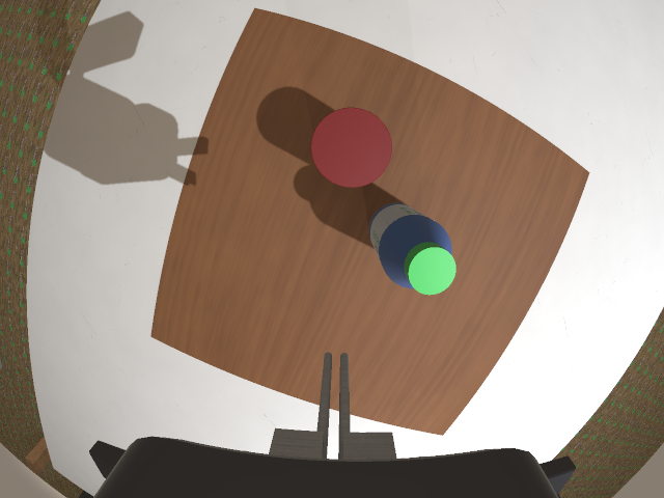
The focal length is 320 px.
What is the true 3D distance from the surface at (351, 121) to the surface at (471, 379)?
33.2 cm
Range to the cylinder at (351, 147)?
20.7 cm
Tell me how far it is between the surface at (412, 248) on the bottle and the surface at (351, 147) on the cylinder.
7.8 cm
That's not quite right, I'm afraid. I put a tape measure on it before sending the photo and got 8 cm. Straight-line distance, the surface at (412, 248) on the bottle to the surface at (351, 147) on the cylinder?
8 cm
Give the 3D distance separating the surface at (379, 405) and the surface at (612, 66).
54.9 cm
